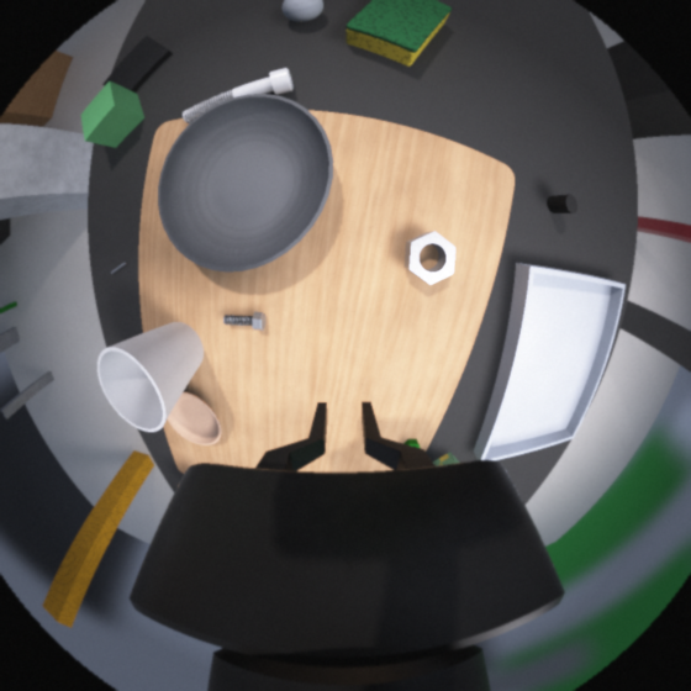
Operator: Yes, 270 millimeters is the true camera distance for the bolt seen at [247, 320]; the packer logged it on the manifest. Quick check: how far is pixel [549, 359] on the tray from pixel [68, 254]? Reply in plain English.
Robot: 2609 millimeters
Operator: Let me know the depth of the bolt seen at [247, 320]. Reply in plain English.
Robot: The camera is 270 millimeters from the bolt seen at [247, 320].
